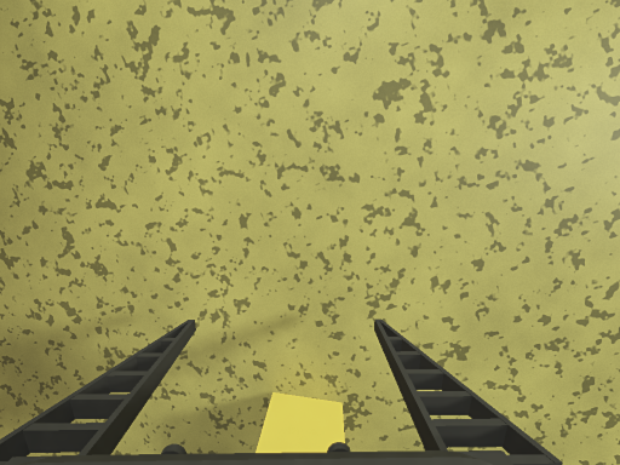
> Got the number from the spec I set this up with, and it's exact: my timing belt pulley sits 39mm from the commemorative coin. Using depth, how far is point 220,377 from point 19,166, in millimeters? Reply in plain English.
Somewhere around 186mm.
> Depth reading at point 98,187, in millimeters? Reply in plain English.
I'd say 151mm.
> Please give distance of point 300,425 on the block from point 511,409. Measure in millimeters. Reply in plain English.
The distance is about 131mm.
